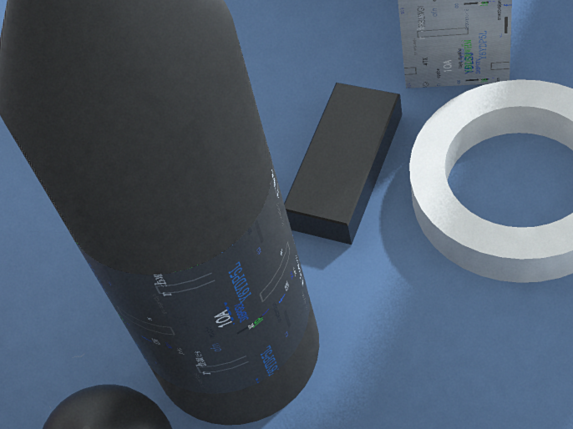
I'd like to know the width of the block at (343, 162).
About 4.1cm.

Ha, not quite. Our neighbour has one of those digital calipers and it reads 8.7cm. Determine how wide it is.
8.7cm wide.

